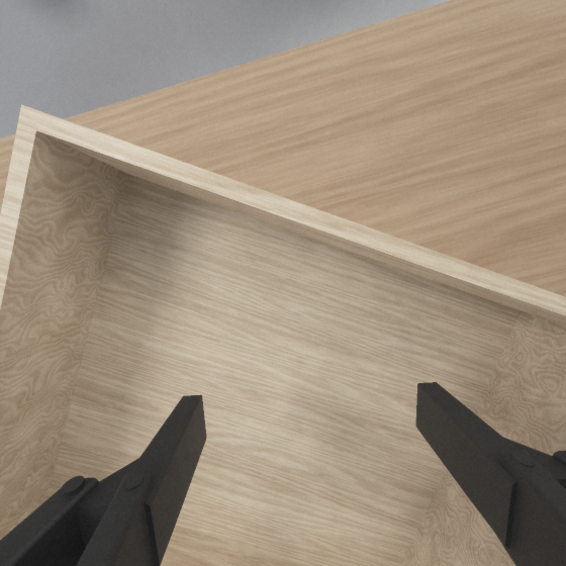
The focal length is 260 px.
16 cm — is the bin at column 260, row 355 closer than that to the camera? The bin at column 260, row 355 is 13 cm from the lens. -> Yes.
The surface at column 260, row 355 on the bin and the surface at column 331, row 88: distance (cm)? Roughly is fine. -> 13 cm.
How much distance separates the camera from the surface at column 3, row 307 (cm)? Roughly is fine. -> 8 cm.
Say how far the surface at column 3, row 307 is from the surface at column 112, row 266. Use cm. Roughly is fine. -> 5 cm.
